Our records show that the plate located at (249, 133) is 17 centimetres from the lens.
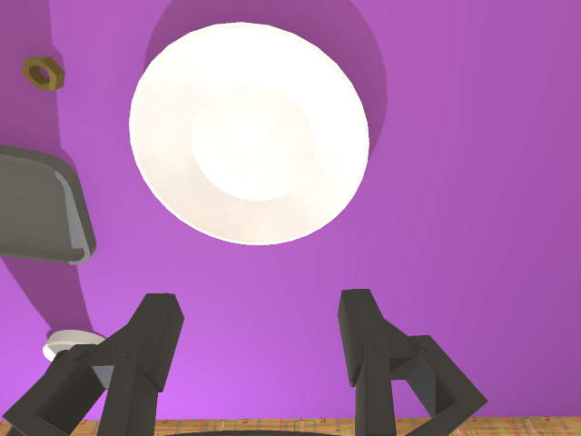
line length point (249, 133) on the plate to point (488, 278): 26 centimetres
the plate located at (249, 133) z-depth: 17 centimetres
